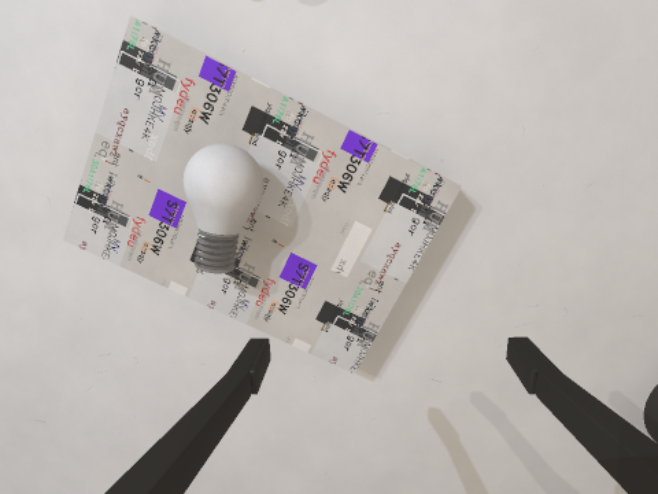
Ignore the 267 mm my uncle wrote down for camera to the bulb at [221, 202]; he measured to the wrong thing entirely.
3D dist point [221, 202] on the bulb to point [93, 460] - 311 mm
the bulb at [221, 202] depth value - 229 mm
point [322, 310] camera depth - 291 mm
